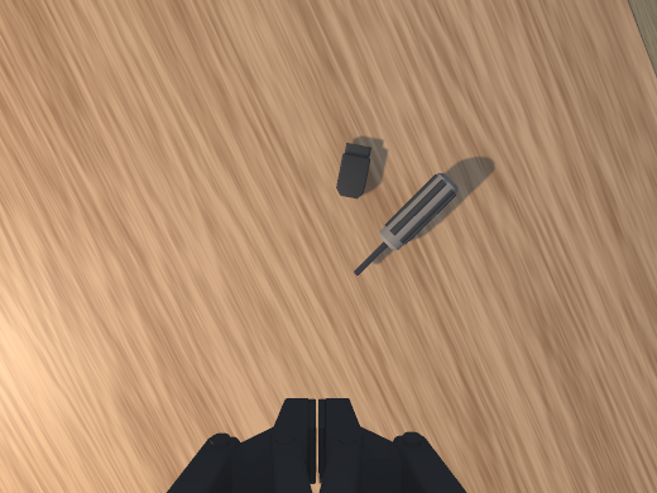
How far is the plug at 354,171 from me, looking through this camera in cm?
43.8 centimeters
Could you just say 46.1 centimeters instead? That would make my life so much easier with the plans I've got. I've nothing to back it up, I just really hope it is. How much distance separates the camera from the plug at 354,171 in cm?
43.8 centimeters
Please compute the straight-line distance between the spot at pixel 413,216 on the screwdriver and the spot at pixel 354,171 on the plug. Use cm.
6.3 centimeters
